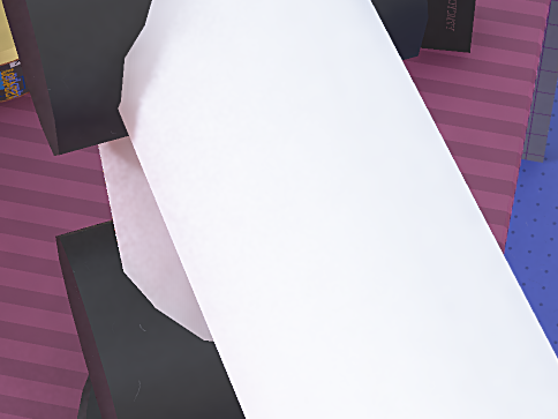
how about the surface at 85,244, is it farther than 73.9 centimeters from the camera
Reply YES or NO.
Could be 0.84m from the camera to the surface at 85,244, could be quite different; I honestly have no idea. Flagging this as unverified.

NO

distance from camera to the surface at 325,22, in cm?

48.6

